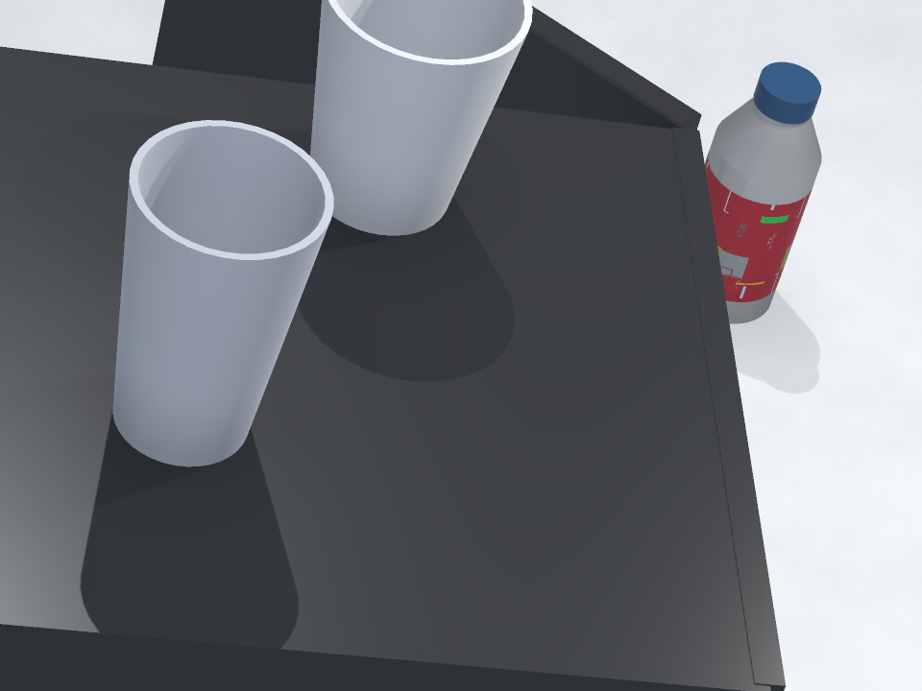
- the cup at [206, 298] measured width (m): 0.06
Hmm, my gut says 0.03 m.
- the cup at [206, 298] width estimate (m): 0.06
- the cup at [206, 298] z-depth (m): 1.3
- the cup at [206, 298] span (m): 0.12
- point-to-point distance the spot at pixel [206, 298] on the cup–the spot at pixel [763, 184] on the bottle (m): 0.58
